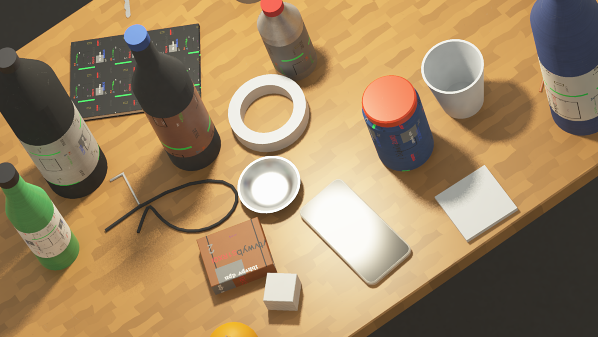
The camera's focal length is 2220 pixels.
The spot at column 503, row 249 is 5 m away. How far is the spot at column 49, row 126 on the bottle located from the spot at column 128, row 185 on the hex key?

Approx. 0.26 m.

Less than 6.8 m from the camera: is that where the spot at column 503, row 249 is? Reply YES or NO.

YES.

